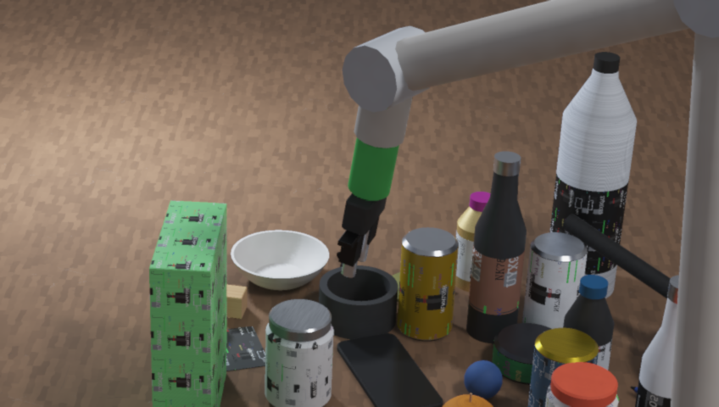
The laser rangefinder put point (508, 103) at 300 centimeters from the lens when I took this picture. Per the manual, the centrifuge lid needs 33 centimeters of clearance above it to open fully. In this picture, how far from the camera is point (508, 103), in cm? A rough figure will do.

300 centimeters

